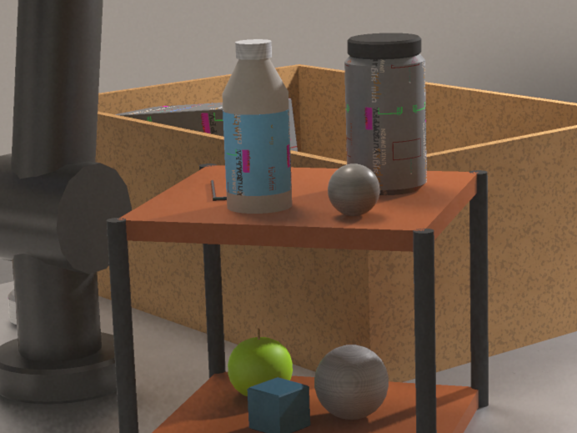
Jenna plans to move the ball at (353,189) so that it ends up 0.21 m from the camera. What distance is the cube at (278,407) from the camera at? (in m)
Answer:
approximately 1.53 metres
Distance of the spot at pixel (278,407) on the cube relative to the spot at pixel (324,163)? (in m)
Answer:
approximately 0.28 metres
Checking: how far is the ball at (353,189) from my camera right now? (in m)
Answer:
approximately 1.43 metres
